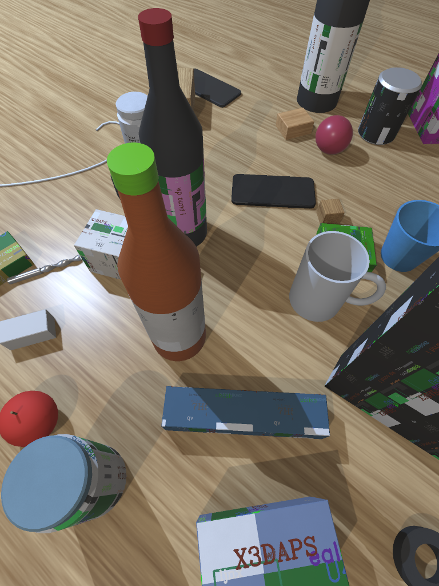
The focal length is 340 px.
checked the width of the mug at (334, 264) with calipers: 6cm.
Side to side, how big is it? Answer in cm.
6 cm
